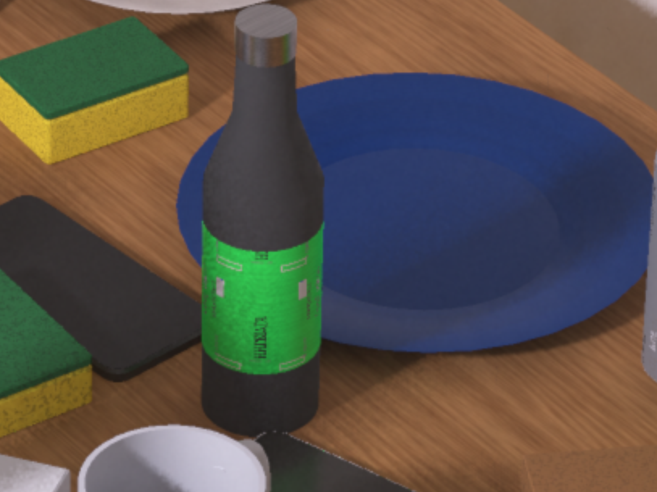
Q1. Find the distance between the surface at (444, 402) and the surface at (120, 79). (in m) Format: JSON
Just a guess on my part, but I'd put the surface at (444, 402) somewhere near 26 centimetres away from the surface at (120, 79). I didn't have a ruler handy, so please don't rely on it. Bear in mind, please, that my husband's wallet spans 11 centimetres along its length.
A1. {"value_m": 0.3}

